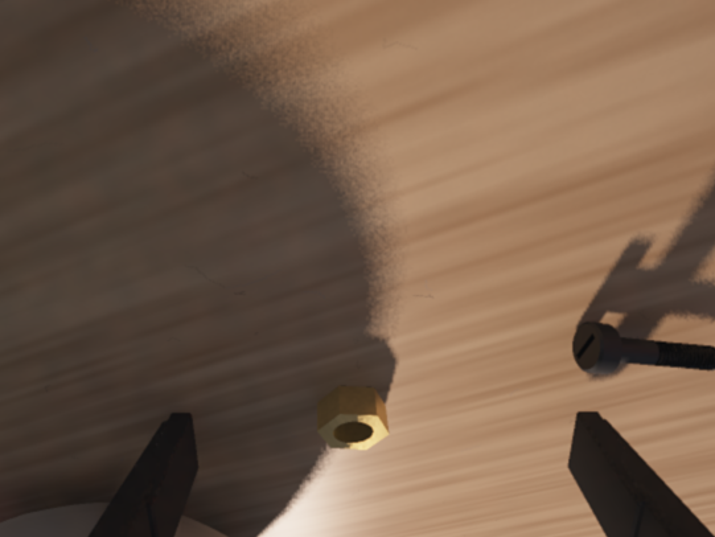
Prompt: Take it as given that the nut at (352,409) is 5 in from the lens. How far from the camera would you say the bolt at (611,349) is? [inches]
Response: About 4.5 in

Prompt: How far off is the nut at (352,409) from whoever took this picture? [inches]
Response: 5 in

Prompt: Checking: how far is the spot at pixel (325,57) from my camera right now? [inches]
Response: About 3 in

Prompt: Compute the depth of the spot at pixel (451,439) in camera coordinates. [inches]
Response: About 6 in

